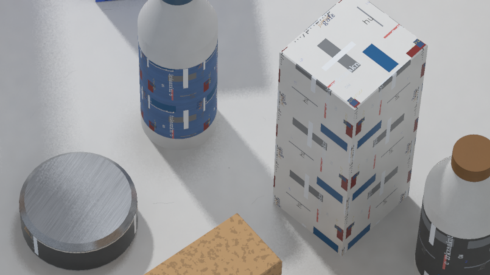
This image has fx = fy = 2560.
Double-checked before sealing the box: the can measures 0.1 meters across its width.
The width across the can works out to 0.1 meters.
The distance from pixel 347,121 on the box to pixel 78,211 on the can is 0.27 meters.
